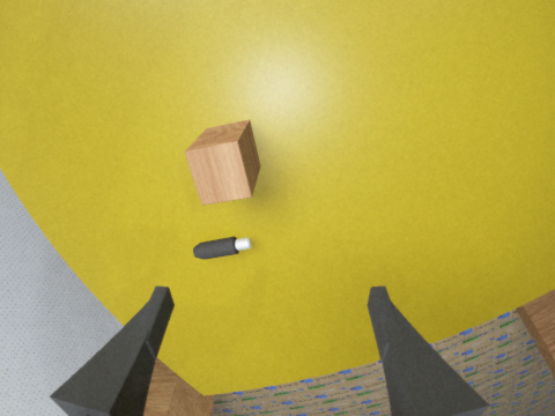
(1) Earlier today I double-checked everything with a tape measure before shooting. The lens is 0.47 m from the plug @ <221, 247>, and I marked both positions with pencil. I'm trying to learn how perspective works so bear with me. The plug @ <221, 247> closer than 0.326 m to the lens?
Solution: No.
